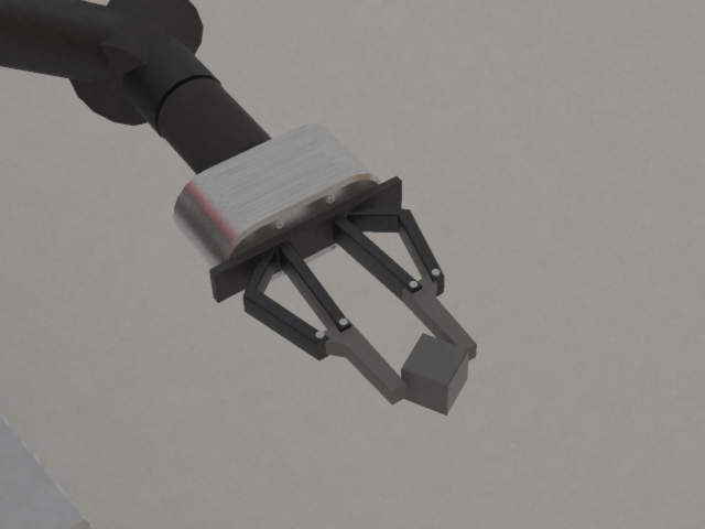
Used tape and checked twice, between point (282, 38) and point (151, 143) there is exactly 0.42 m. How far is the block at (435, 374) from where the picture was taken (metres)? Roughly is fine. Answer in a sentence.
The distance from the camera to the block at (435, 374) is 0.9 m.
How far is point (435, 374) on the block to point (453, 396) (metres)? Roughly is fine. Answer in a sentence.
As the crow flies, point (435, 374) on the block to point (453, 396) is 0.03 m.
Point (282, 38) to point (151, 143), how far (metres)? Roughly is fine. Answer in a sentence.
Measured point to point, point (282, 38) and point (151, 143) are 0.42 m apart.
